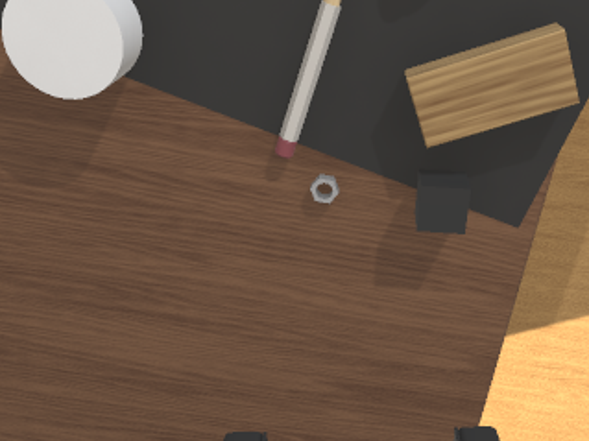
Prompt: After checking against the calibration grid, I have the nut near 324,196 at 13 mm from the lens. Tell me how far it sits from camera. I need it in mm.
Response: That 13 mm doesn't fit this picture. I'd estimate 391 mm.

